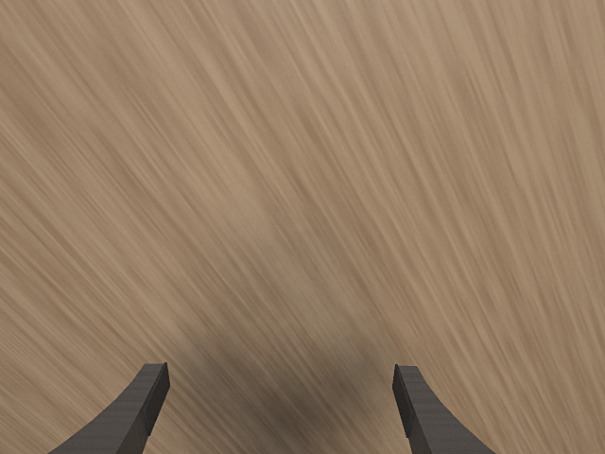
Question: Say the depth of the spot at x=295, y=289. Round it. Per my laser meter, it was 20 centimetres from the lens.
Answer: 20 centimetres

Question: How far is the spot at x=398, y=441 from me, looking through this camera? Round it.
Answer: about 24 centimetres

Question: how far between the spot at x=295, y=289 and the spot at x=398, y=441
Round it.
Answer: about 13 centimetres

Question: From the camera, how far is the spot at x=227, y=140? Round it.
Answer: about 17 centimetres

